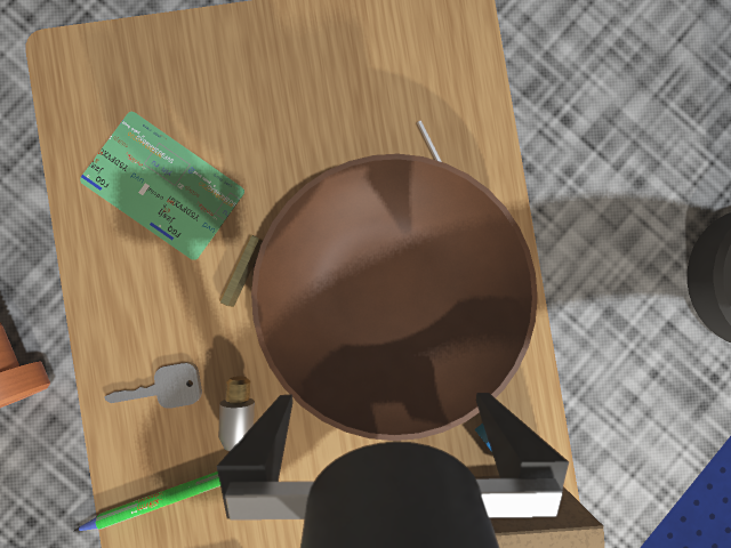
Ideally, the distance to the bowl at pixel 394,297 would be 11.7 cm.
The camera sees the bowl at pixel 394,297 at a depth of 22.9 cm.
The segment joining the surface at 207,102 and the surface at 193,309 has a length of 12.9 cm.
